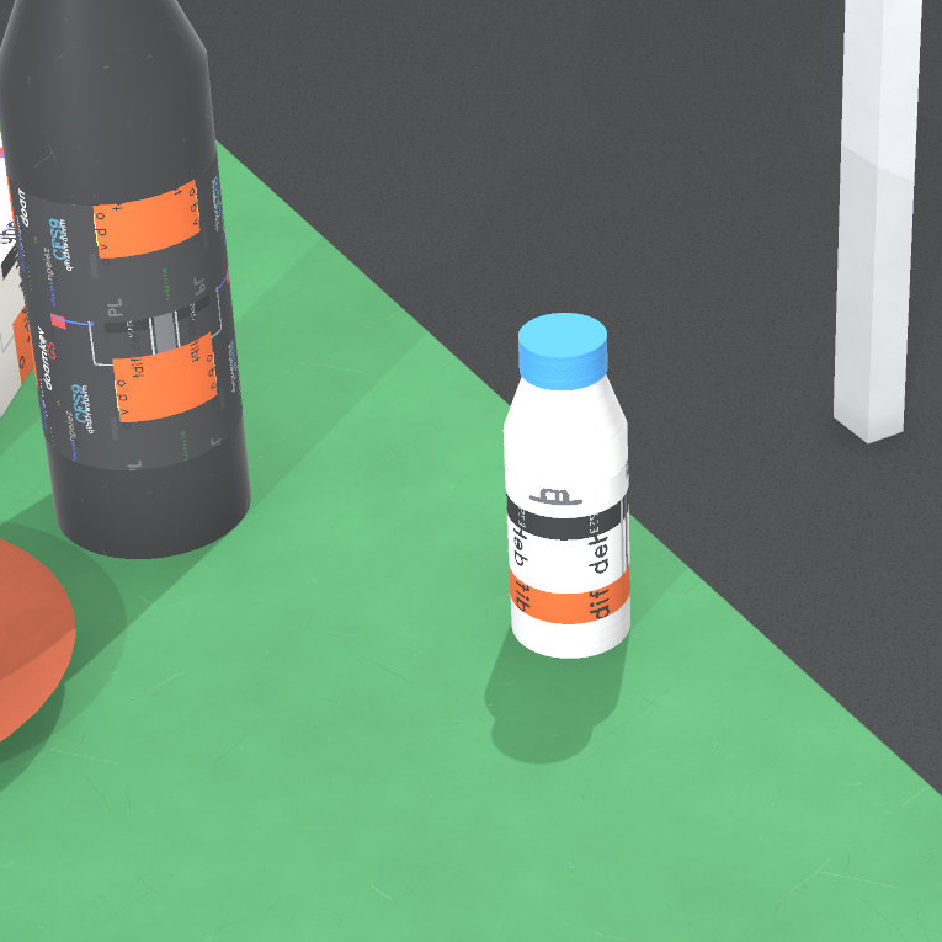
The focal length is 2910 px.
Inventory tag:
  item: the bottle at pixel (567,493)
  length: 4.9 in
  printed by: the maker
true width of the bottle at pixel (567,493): 1.6 in
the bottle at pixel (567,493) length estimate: 4.9 in
